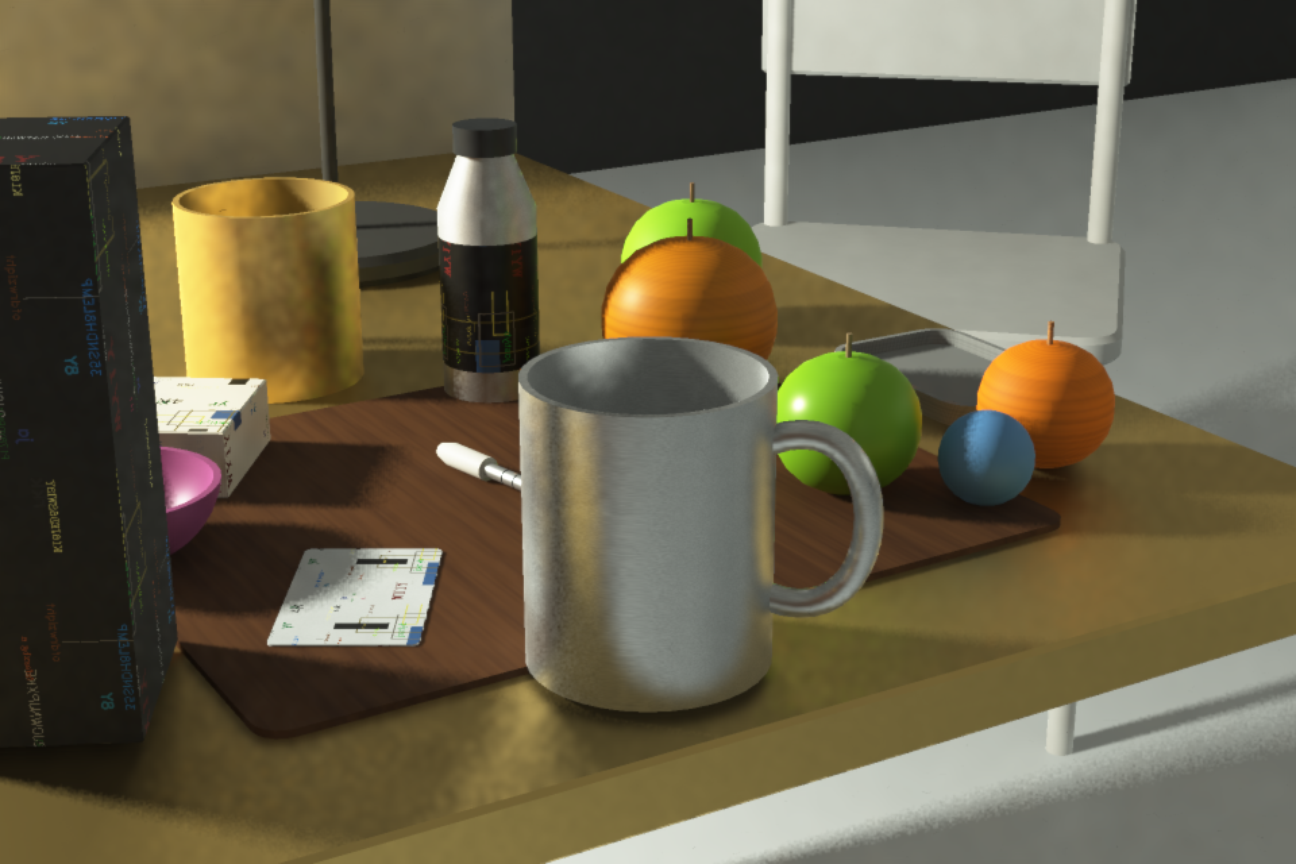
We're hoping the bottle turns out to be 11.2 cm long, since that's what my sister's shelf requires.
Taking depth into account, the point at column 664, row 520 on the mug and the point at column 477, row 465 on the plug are 23.1 cm apart.
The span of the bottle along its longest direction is 13.4 cm.
